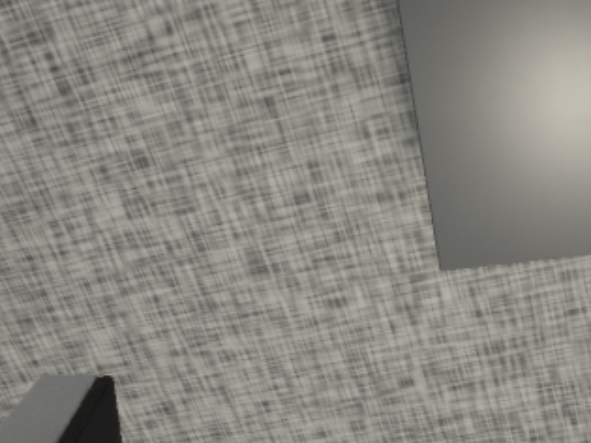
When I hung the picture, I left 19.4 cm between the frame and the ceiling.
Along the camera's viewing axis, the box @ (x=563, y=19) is 28 cm out.
